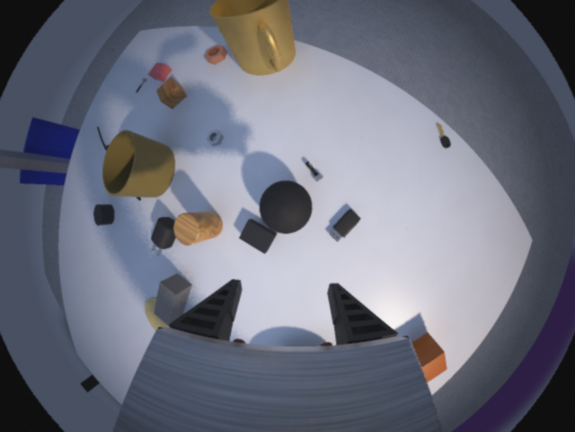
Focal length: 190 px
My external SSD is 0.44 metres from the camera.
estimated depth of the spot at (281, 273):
0.238 metres
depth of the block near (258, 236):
0.223 metres
